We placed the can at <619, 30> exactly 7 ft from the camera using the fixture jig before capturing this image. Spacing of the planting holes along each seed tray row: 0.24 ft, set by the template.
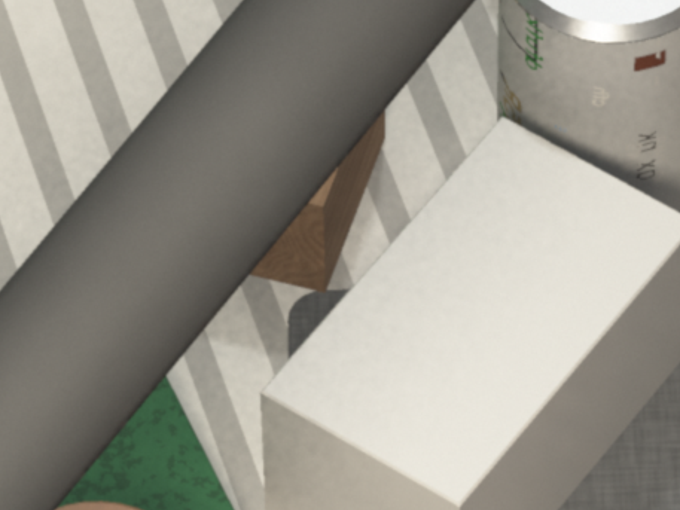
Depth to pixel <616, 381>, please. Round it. 7 ft
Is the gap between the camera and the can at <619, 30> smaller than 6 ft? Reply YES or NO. NO
